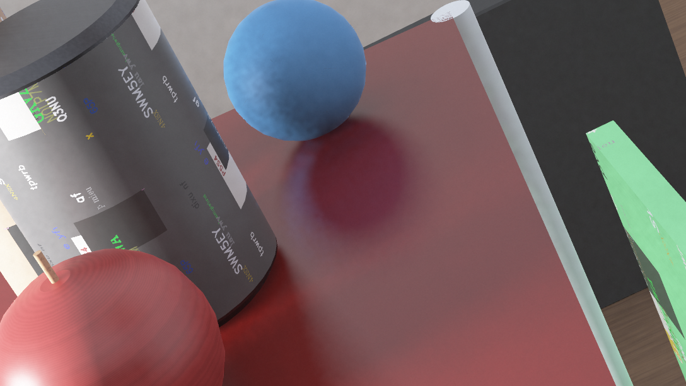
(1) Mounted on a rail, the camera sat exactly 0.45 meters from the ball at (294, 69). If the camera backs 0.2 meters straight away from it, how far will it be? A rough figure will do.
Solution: 0.65 meters
